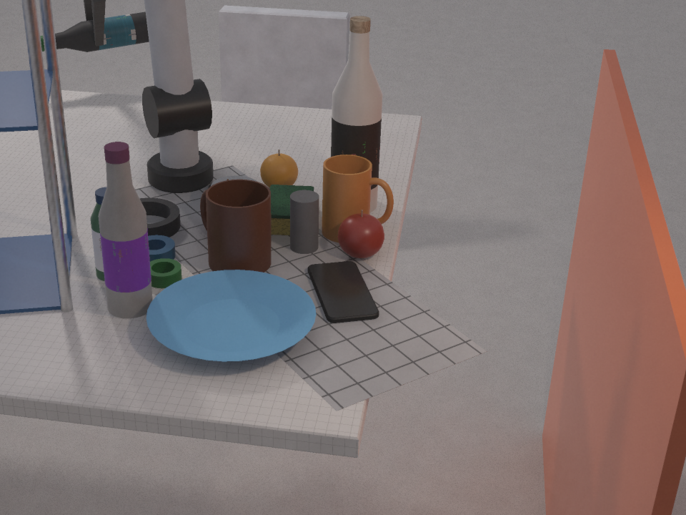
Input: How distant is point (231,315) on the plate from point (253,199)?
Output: about 0.2 m
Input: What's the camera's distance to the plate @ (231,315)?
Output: about 1.33 m
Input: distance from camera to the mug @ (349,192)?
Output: about 1.47 m
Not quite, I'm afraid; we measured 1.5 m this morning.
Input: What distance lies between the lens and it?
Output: 1.5 m
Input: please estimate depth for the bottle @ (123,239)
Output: about 1.29 m
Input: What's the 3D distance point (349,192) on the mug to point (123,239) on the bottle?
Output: about 0.37 m
